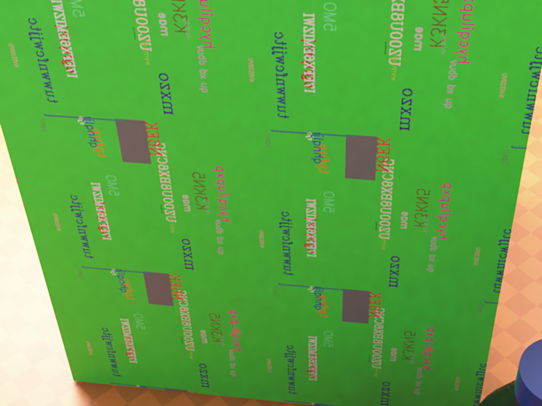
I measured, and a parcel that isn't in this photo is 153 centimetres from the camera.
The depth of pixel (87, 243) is 47 centimetres.
